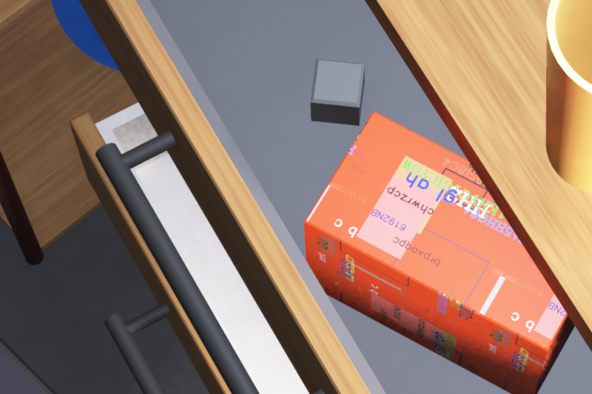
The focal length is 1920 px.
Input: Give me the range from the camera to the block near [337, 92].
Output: 92.6 centimetres
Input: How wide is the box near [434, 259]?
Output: 12.3 centimetres
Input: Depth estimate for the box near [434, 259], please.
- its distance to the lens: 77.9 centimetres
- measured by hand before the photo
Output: 77.9 centimetres
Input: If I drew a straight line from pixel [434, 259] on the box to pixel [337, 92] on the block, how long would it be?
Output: 12.1 centimetres
